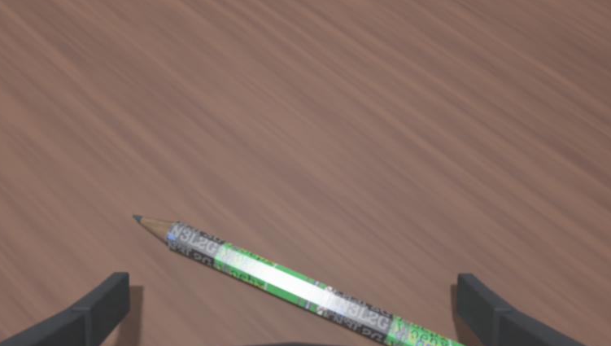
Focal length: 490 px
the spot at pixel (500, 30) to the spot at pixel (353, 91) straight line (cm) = 7.2
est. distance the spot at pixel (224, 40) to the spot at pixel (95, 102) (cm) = 5.9
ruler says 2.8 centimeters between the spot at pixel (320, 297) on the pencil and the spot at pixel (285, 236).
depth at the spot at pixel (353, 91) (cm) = 20.5
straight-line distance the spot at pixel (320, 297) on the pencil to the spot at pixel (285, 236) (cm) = 2.8
